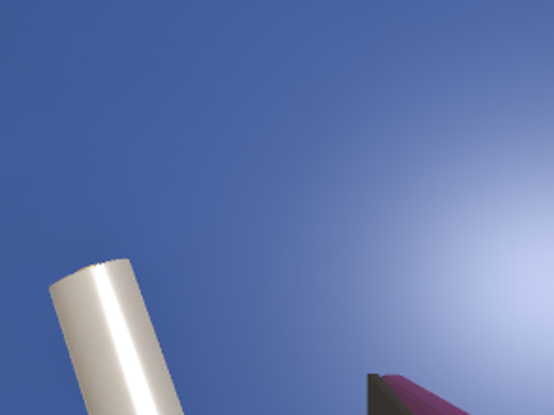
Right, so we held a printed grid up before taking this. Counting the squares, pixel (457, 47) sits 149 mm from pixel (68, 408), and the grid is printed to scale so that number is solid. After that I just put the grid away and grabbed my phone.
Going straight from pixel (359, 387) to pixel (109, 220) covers 79 mm.
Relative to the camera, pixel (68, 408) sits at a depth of 139 mm.
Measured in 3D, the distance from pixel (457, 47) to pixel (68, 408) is 149 mm.
